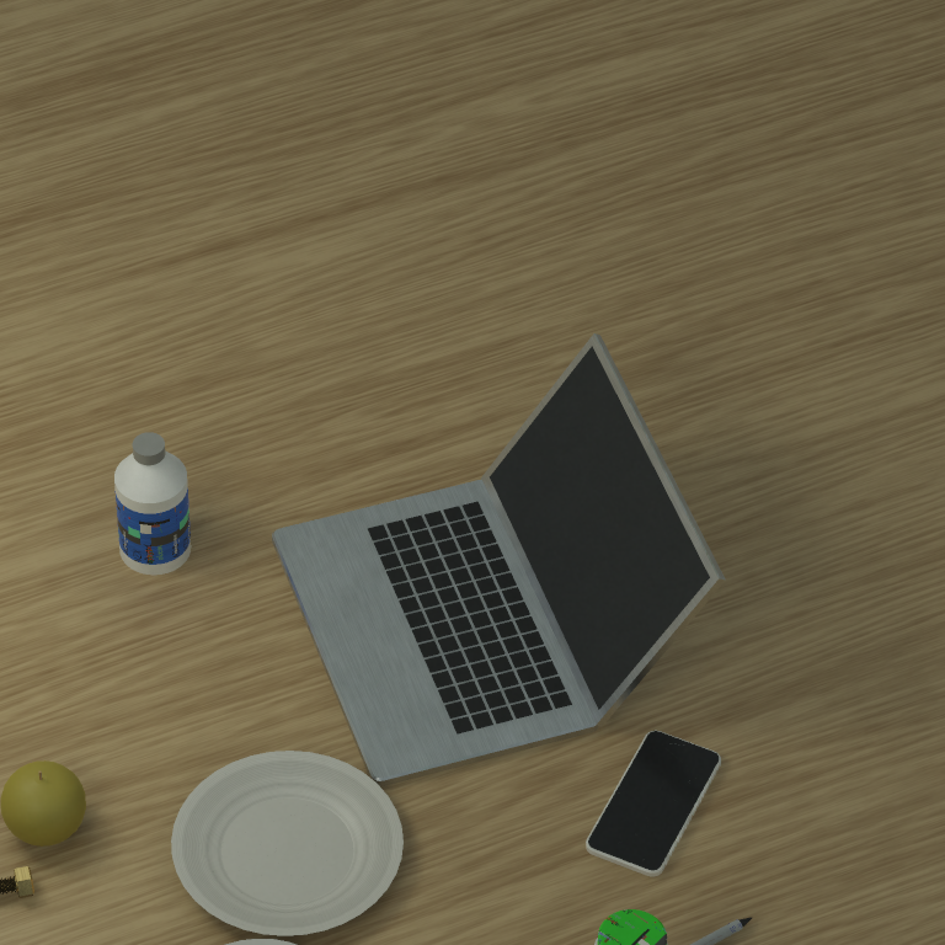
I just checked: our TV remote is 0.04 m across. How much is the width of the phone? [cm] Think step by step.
Depth ≈ 361.1 cm
Edges: (618, 784), (688, 822)
Apparent size = sqrt((688 - 618)^2 + (822 - 784)^2) = 80 px
Focal length ≈ 4040 px
Real size = depth * apparent size / focal length = 361.1 * 80 / 4040 = 7.2 cm
